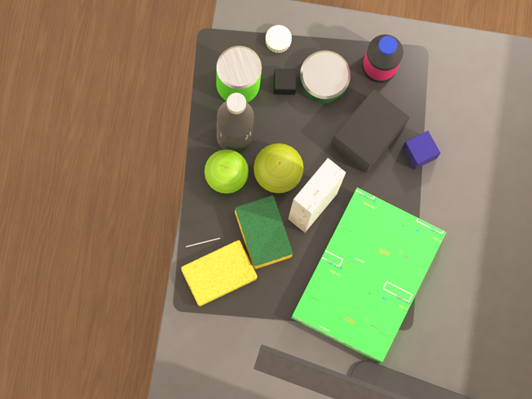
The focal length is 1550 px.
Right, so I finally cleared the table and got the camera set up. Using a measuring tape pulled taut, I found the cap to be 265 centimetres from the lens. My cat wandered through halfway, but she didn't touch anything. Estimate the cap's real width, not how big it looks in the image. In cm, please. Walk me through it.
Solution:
Distance from the camera = 265.0 cm (your figure)
Edges: (265, 38), (291, 38)
Size in the image = 291 - 265 = 26 px
Actual size = distance from the camera * size in the image / focal length = 265.0 * 26 / 1550 = 4.4 cm
